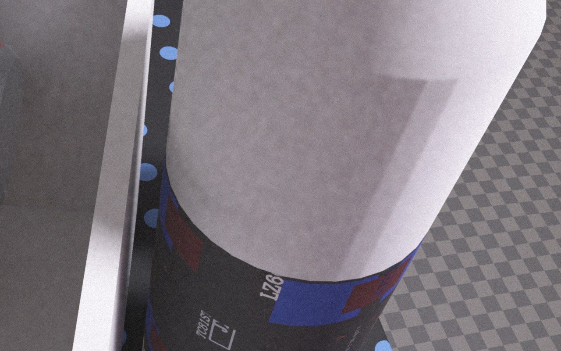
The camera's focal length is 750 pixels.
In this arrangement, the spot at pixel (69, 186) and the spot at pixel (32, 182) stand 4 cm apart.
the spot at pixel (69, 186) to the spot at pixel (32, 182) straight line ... 4 cm
